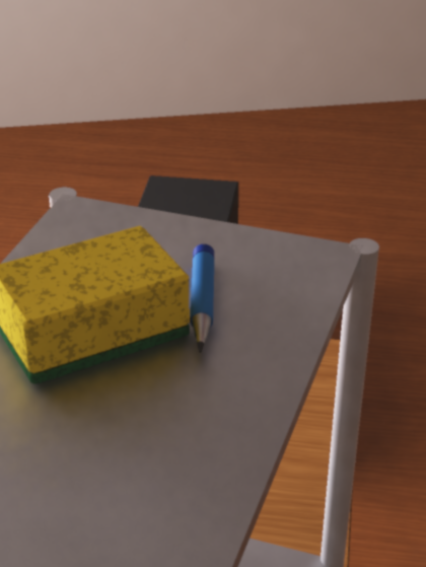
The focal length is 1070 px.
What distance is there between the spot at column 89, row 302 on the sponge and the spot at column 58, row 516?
0.109 m
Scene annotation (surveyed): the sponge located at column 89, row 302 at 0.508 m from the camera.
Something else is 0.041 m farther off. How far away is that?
0.549 m
